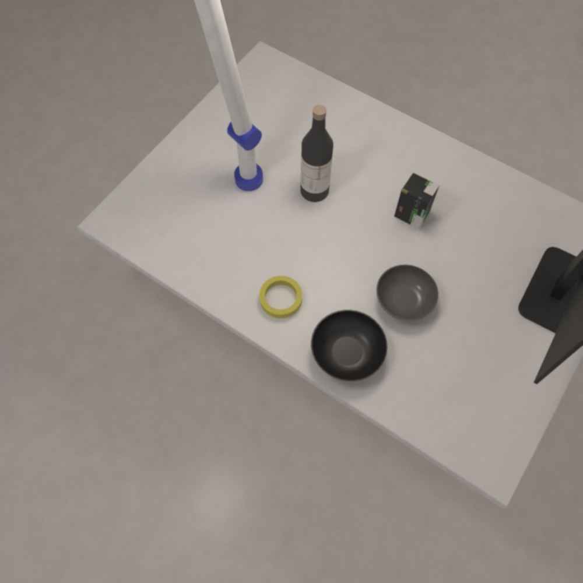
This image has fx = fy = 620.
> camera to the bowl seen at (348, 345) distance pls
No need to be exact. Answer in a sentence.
Relative to the camera, the bowl seen at (348, 345) sits at a depth of 1.4 m.
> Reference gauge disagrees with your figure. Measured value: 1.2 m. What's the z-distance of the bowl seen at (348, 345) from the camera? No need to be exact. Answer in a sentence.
The distance between the lens and the bowl seen at (348, 345) is 1.2 m.
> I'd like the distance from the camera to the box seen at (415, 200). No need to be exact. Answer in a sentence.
The distance between the lens and the box seen at (415, 200) is 1.2 m.
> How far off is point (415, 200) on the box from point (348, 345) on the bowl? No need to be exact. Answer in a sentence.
The straight-line distance between point (348, 345) on the bowl and point (415, 200) on the box is 0.3 m.
